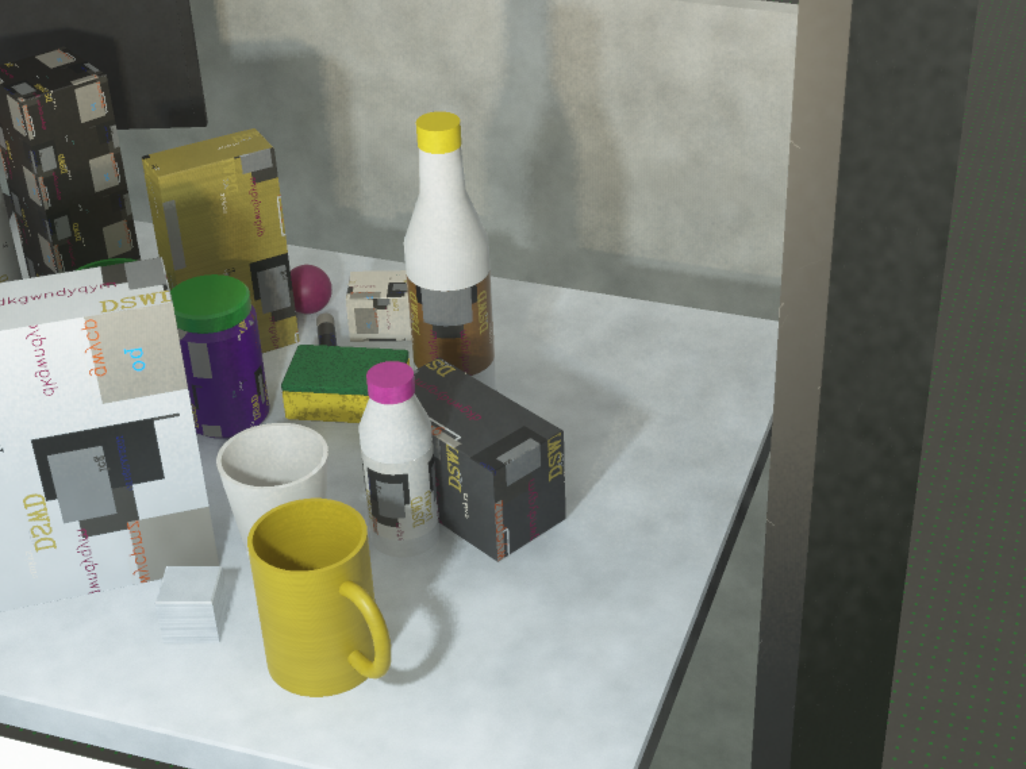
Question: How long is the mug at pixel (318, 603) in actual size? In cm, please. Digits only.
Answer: 12

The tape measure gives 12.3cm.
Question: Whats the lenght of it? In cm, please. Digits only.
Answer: 12.3

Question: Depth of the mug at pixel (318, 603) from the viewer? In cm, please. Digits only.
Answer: 105.9

